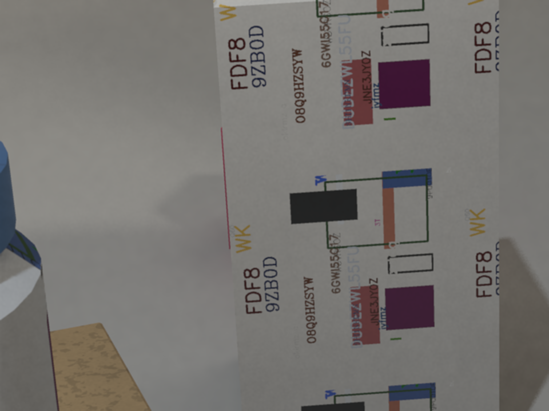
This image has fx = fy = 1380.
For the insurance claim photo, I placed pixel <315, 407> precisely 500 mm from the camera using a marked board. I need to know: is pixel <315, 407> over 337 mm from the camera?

Yes.

